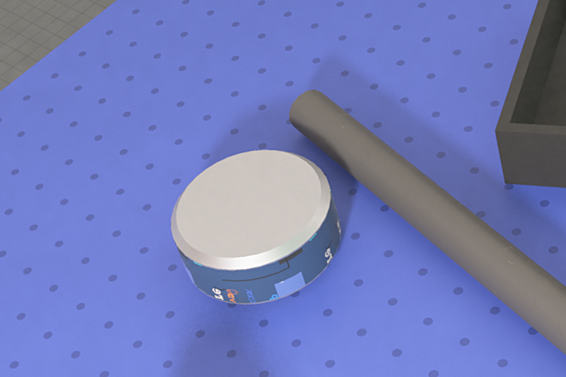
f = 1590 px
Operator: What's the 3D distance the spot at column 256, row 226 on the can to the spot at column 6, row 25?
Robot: approximately 183.4 centimeters
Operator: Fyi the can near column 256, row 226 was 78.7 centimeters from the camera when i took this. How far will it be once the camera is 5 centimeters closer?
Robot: 73.7 centimeters
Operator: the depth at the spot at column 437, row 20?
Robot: approximately 92.3 centimeters
